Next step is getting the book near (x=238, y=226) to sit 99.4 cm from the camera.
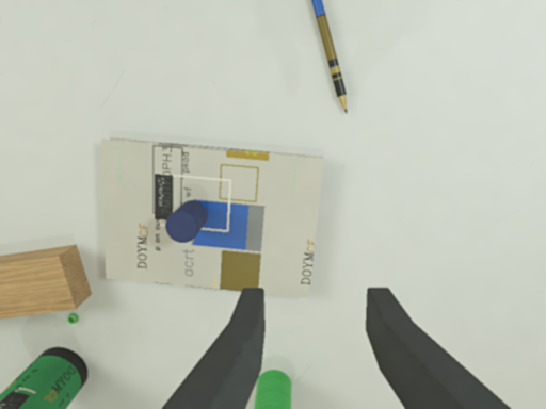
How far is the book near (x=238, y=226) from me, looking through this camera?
~35.3 cm
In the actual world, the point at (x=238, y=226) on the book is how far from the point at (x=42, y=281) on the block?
~19.5 cm
